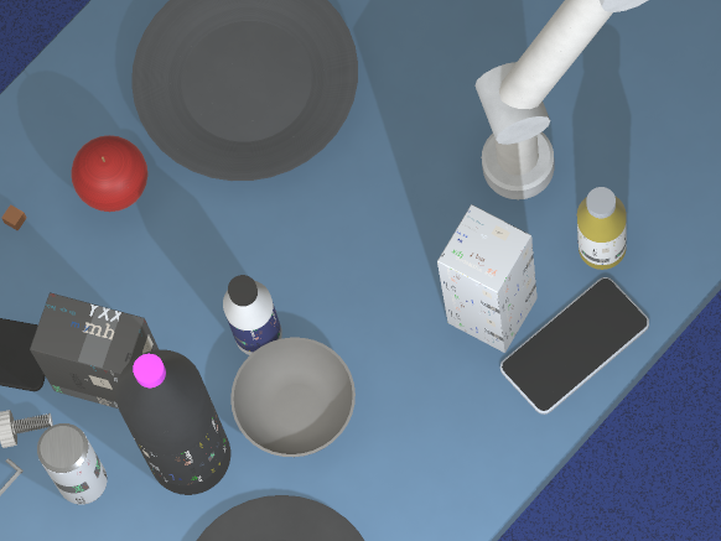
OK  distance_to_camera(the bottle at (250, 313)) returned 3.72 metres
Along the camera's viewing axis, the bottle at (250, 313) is 3.72 metres out.
